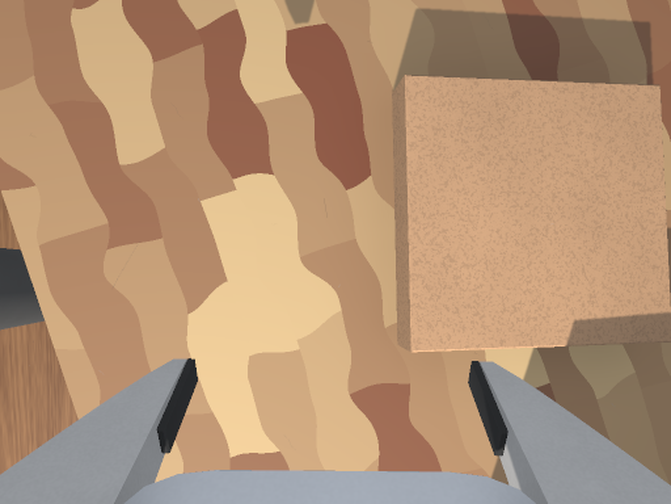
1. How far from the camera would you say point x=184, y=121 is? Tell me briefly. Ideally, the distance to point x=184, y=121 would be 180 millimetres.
227 millimetres, roughly.
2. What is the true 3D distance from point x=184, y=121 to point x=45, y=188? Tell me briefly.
Around 70 millimetres, point to point.
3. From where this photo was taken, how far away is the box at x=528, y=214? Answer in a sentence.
That's 222 millimetres.
